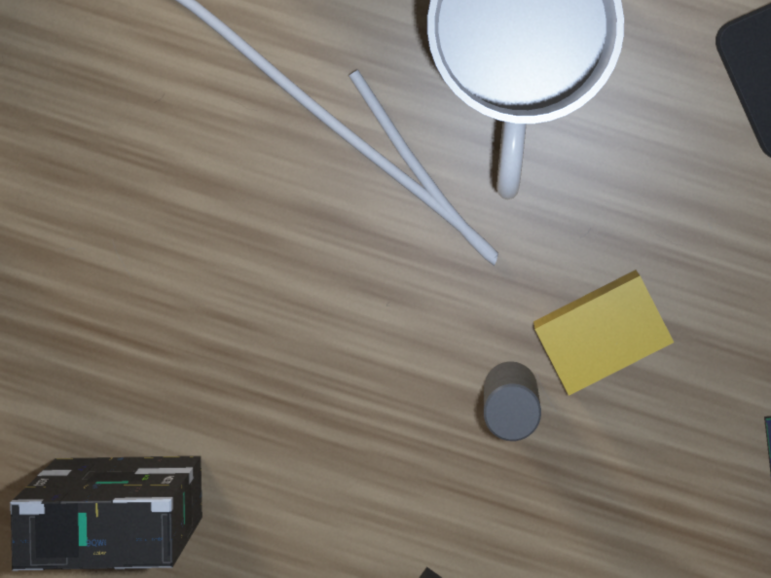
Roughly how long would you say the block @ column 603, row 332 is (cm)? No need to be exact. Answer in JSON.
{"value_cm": 5}
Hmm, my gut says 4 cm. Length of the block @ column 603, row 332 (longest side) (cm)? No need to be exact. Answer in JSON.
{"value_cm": 5}
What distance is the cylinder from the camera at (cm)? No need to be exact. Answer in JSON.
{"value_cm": 85}
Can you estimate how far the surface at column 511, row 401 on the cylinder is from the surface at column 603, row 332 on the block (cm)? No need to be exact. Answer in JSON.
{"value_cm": 6}
